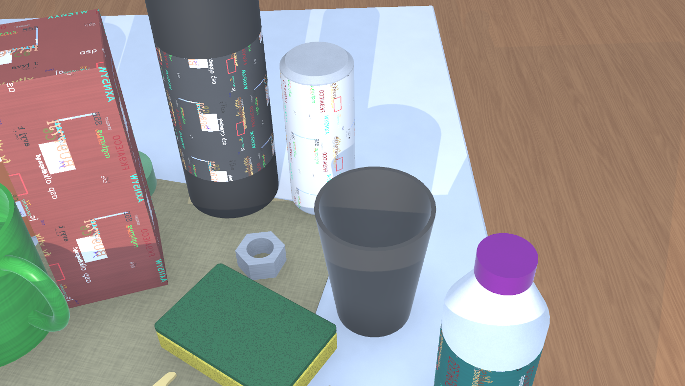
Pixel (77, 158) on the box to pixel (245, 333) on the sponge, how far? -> 15.3cm.
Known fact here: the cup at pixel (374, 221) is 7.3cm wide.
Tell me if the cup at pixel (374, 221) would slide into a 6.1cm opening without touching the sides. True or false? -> False.
